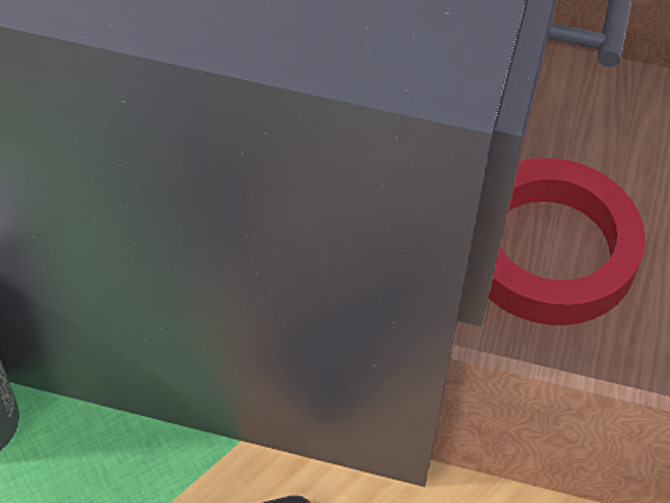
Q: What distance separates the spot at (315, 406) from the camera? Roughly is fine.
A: 0.7 metres.
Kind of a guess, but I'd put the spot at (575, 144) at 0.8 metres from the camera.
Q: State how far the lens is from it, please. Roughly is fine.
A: 0.87 metres.
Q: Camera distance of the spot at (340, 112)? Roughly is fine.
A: 0.5 metres.
